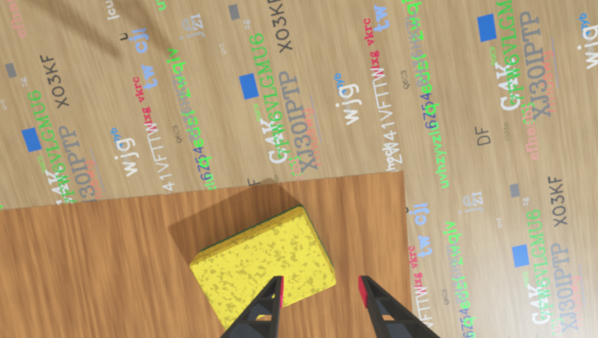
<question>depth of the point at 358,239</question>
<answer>About 0.313 metres.</answer>
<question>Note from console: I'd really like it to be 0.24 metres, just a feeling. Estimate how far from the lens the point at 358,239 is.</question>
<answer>About 0.313 metres.</answer>
